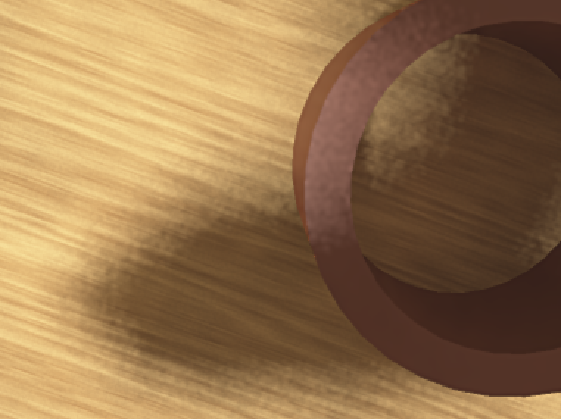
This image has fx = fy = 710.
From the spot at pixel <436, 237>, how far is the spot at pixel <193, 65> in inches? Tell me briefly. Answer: The distance is about 3.4 in.
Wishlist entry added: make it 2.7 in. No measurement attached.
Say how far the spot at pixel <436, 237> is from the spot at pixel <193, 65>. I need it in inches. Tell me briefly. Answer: Close to 3.4 in.
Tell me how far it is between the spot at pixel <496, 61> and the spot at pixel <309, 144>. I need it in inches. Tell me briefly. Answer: It comes to 3 in.
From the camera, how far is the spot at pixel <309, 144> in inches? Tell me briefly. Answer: That's 6.3 in.
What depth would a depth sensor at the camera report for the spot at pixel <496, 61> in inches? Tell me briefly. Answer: Depth: 8.1 in.
